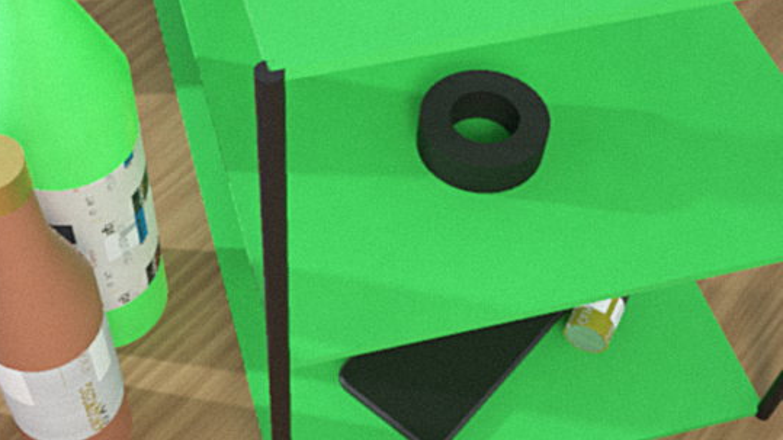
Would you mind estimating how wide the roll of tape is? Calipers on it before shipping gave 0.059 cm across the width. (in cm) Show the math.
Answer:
0.059 cm can't be right, so I'll go by the picture.
Depth ≈ 51.0 cm
Edge pixels: (417, 123), (547, 139)
Apparent size = √((547 − 417)² + (139 − 123)²) = 131 px
Focal length ≈ 1130 px
Real size = depth × apparent size ÷ focal length = 51.0 × 131 ÷ 1130 = 5.9 cm
